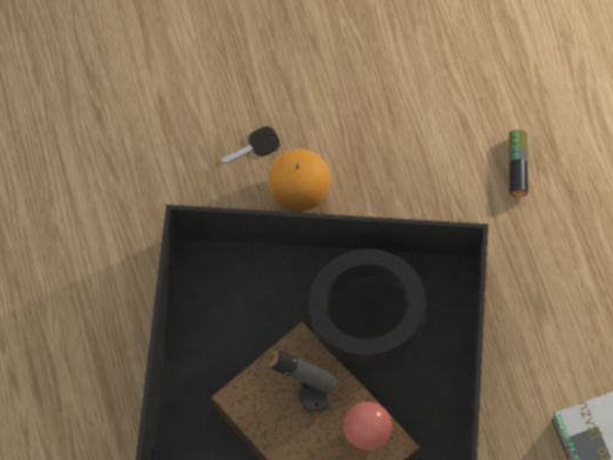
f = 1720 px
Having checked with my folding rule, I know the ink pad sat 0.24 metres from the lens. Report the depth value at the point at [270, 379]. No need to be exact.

about 1.6 metres

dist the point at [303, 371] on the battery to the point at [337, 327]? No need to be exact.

about 0.1 metres

